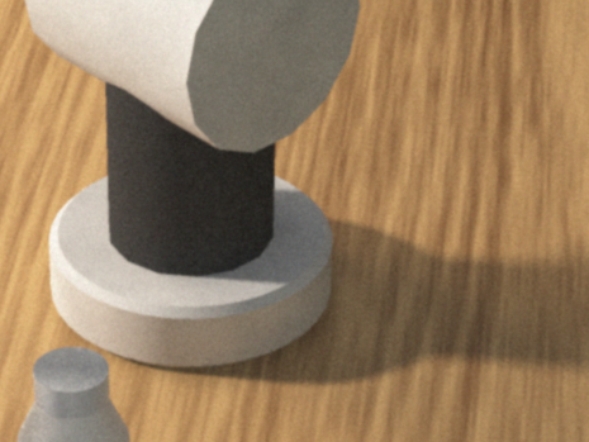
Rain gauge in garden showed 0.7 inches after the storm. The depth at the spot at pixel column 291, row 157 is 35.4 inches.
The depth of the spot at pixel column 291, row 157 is 35.4 inches.
